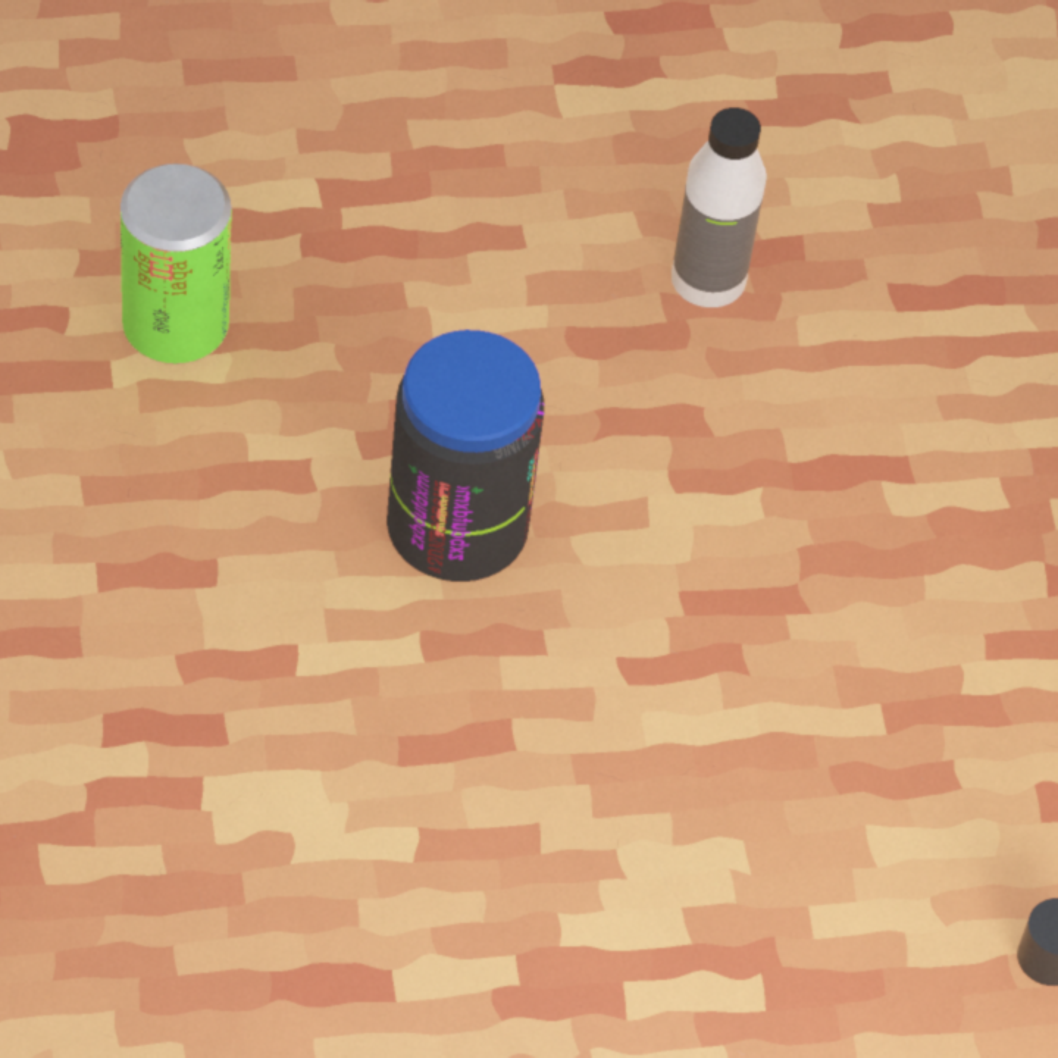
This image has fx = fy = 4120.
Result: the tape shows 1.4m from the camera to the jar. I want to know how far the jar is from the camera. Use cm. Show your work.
Distance = 140.0 cm (your figure)
So the depth is 140.0 cm.
